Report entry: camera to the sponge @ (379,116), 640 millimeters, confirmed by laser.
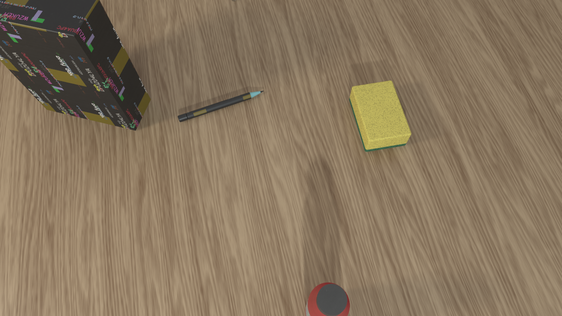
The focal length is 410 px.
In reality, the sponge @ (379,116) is 73 millimeters wide.
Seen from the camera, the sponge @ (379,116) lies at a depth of 640 millimeters.
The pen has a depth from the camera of 684 millimeters.
